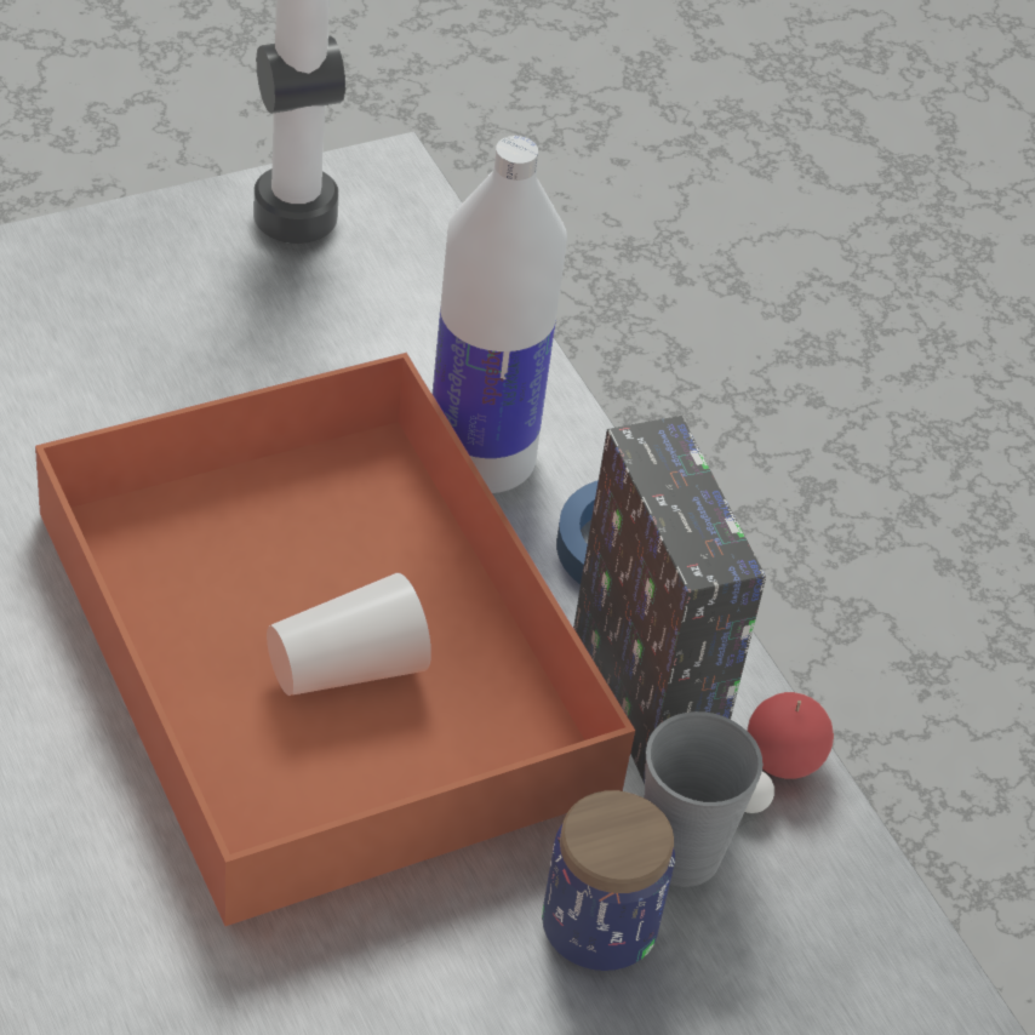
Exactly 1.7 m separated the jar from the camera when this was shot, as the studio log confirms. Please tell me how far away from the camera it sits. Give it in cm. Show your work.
Depth = 170.0 cm, as given
So the depth is 170.0 cm.
